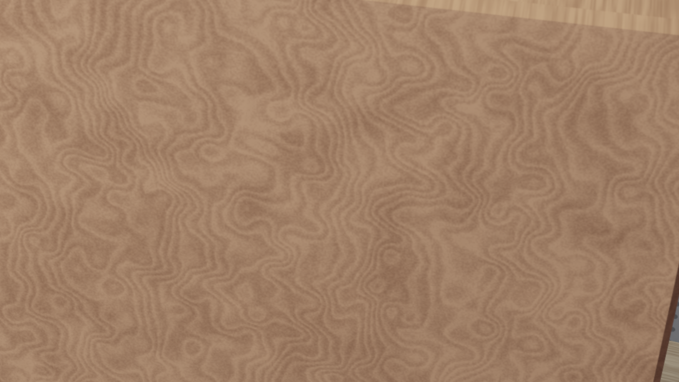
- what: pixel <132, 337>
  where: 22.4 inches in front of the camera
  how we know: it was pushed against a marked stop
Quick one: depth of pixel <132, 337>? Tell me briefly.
The range from the camera to pixel <132, 337> is 22.4 inches.
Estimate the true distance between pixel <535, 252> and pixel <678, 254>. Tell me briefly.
A string stretched from pixel <535, 252> to pixel <678, 254> would measure 1.8 inches.
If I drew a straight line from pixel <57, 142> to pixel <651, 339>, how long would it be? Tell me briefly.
A string stretched from pixel <57, 142> to pixel <651, 339> would measure 8.5 inches.
